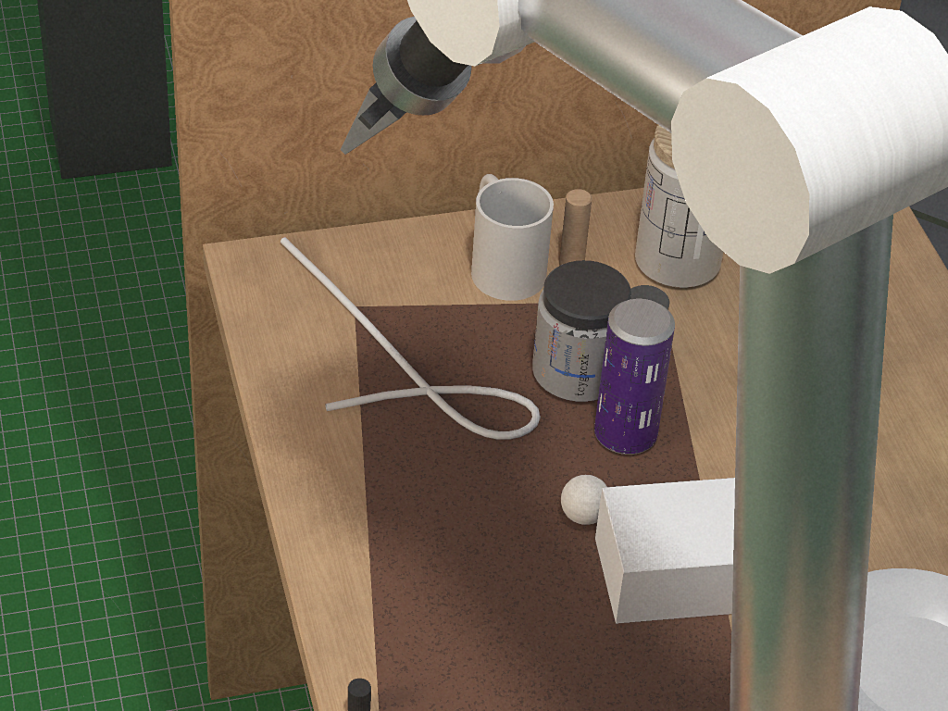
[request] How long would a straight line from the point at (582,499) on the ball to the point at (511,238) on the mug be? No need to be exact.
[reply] A string stretched from the point at (582,499) on the ball to the point at (511,238) on the mug would measure 27 cm.
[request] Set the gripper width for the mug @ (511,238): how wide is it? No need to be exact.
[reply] Edge to edge, the mug @ (511,238) spans 7 cm.
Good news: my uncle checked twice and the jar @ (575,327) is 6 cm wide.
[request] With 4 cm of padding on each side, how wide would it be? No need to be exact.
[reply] Going by the figure you gave, it's 14 cm.
